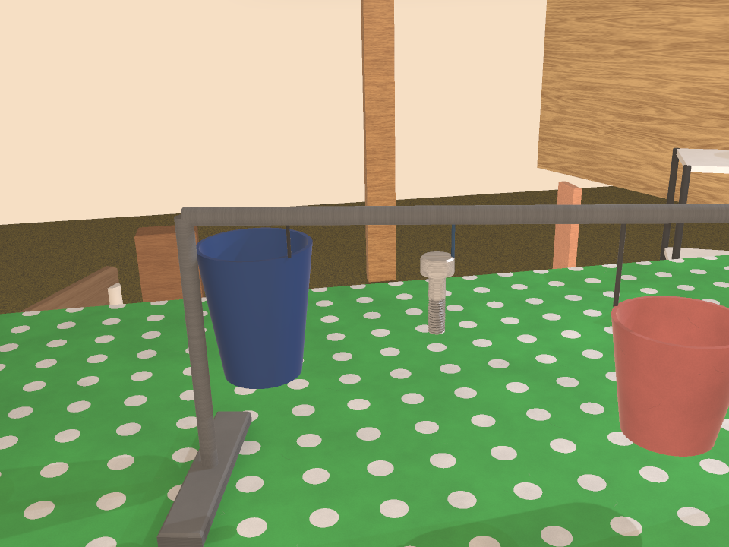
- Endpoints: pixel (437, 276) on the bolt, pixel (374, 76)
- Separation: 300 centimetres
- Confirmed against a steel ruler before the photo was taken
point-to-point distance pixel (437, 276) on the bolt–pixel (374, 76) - 300 centimetres
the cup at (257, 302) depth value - 50 centimetres
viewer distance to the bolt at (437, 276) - 49 centimetres
